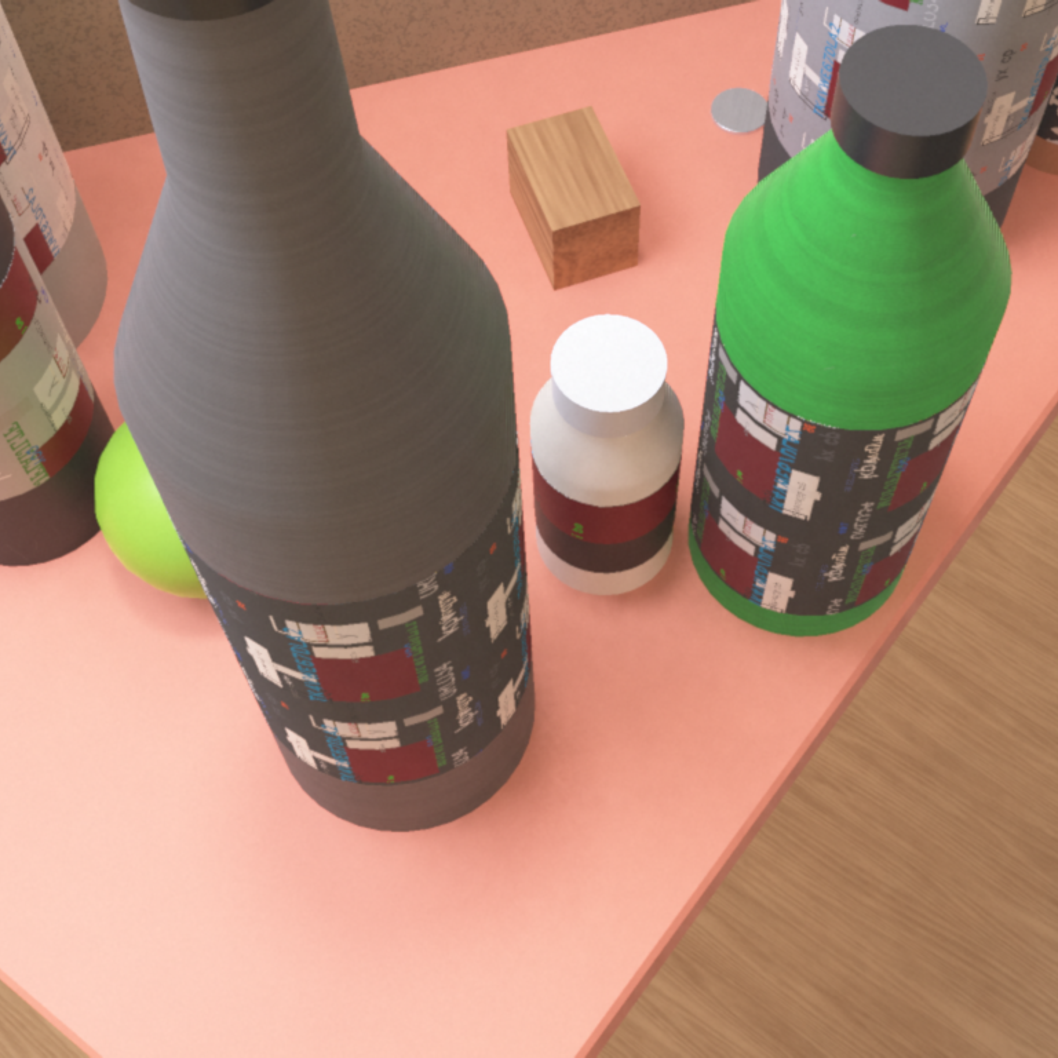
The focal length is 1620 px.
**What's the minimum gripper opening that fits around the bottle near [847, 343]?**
6.6 centimeters

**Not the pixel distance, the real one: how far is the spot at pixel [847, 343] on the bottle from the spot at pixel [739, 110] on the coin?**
24.7 centimeters

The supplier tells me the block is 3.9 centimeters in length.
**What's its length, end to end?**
3.9 centimeters

